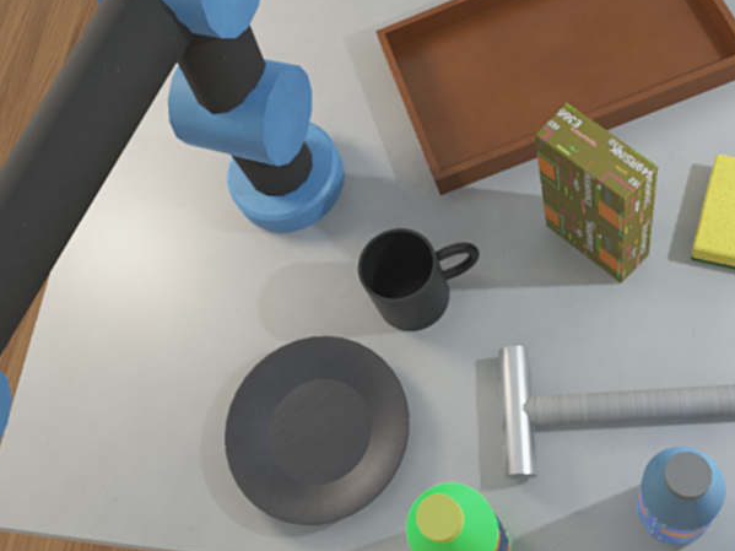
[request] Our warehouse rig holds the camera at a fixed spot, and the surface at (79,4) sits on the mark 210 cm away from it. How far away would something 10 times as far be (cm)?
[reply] That would be 2100 centimetres.
